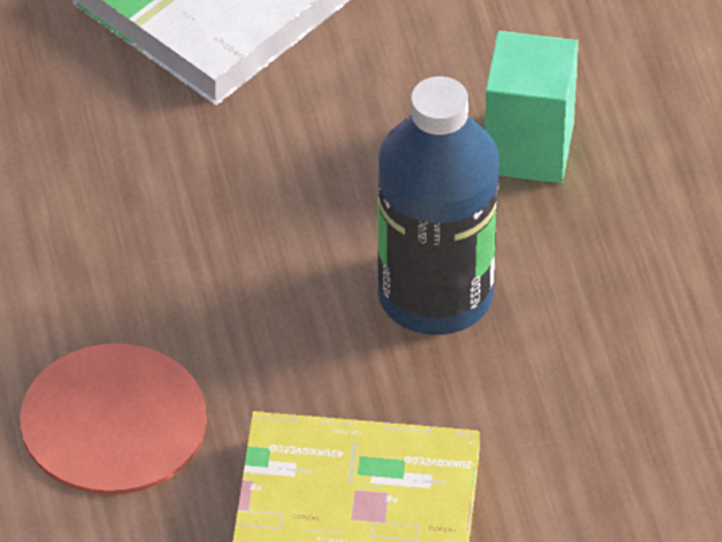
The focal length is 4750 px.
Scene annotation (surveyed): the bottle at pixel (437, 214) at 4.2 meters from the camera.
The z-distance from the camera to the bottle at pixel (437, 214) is 4.2 meters.
